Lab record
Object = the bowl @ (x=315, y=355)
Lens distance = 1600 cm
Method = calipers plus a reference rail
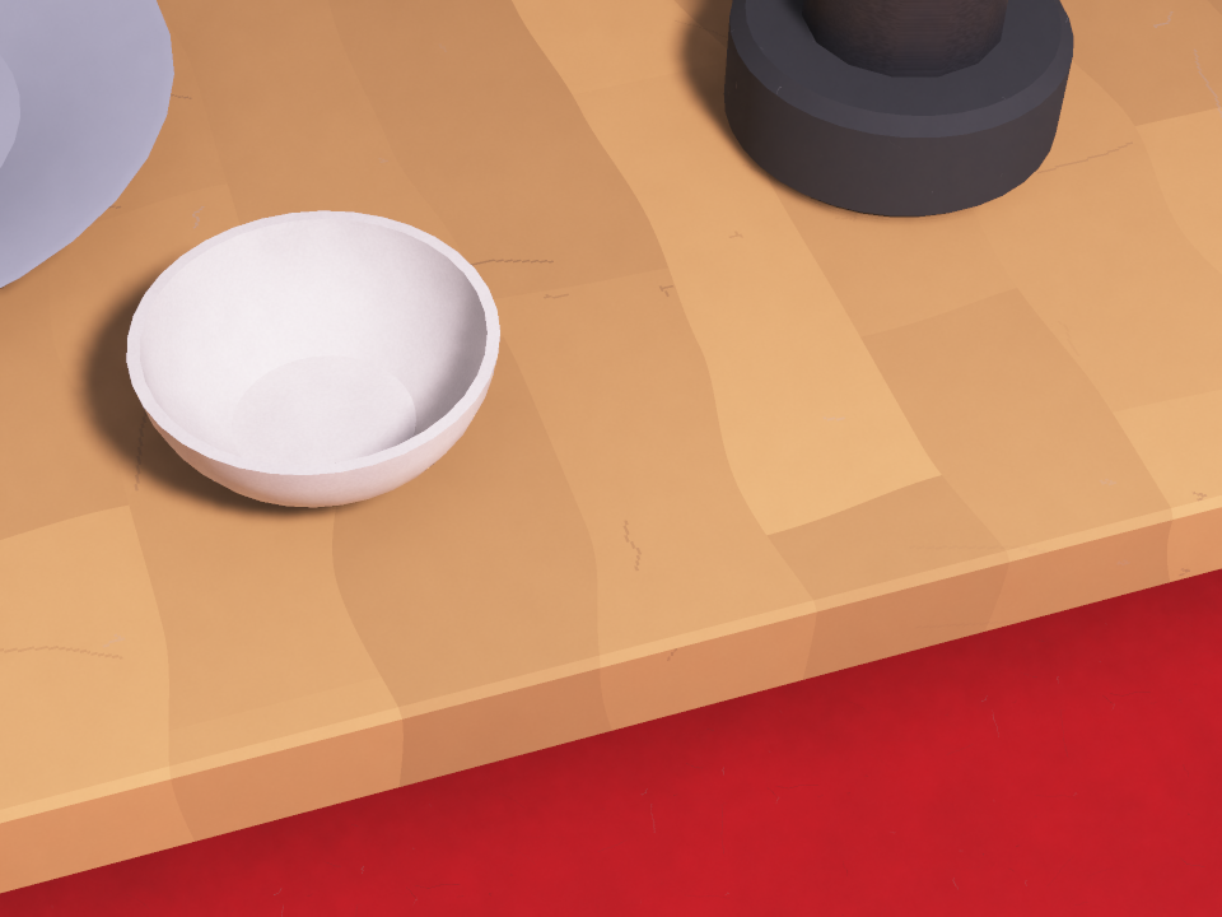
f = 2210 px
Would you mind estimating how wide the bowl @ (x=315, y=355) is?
8.5 cm

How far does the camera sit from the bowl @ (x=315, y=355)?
1600 cm can't be right. It looks like about 55.2 cm.

